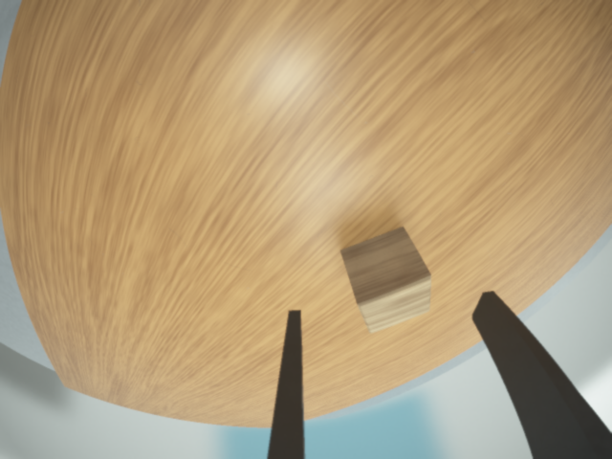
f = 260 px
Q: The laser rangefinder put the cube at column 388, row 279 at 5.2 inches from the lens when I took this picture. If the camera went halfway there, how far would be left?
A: 2.6 inches
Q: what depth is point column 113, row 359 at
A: 9.6 inches
